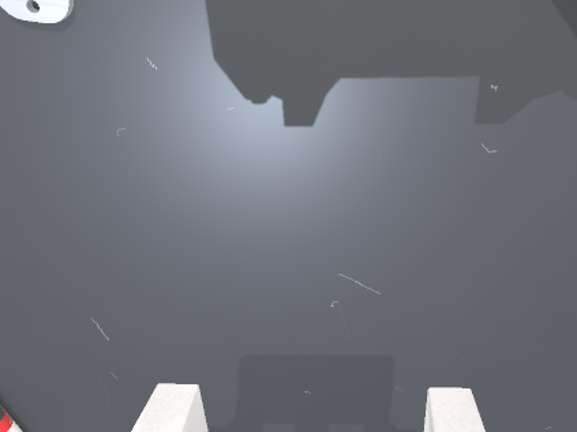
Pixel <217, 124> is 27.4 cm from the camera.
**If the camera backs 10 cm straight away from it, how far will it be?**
37.4 cm

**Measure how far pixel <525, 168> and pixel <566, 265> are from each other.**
~7 cm

